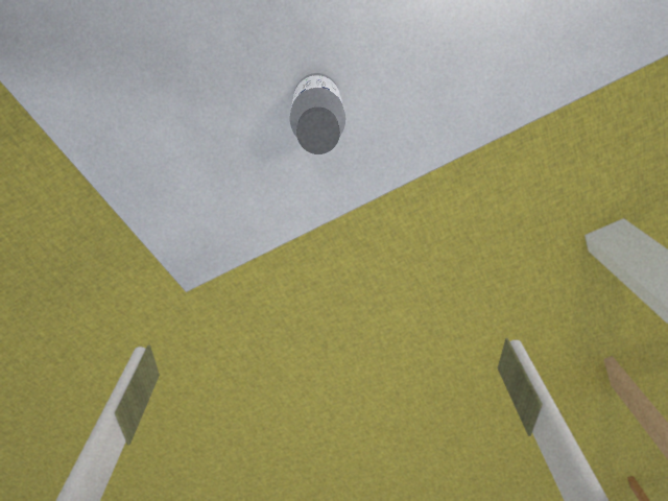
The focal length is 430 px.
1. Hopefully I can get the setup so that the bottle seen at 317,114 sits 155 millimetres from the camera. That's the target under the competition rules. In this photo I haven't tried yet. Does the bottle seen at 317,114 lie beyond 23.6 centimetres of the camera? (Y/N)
Y
